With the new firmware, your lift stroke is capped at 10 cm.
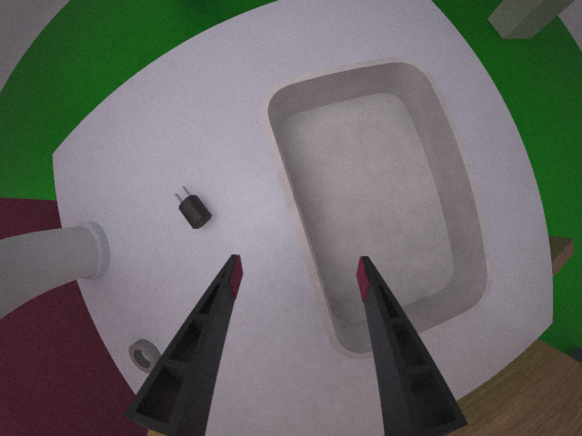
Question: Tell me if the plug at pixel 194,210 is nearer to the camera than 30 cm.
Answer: yep

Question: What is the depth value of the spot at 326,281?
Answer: 25.1 cm

